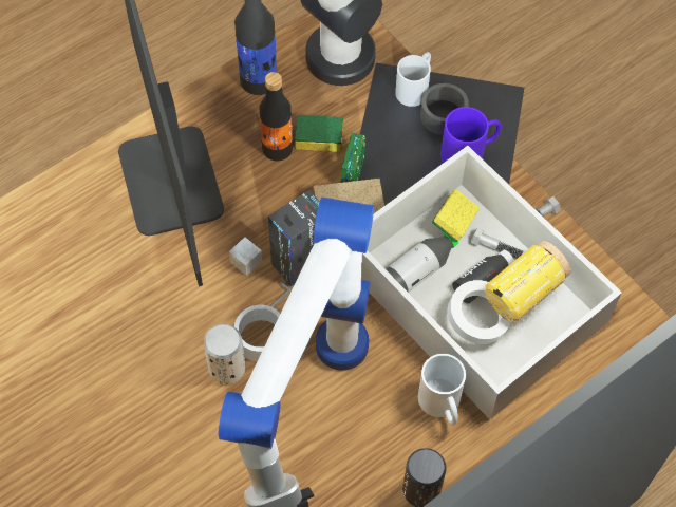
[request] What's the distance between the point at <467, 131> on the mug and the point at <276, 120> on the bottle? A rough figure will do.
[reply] The Euclidean distance from the point at <467, 131> on the mug to the point at <276, 120> on the bottle measures 39 centimetres.
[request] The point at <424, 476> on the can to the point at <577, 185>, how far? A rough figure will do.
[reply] As the crow flies, the point at <424, 476> on the can to the point at <577, 185> is 147 centimetres.
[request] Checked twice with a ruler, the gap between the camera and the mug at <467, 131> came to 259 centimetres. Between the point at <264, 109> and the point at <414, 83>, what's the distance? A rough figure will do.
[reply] The Euclidean distance from the point at <264, 109> to the point at <414, 83> measures 32 centimetres.
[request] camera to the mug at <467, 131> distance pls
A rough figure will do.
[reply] The camera sees the mug at <467, 131> at a depth of 259 centimetres.
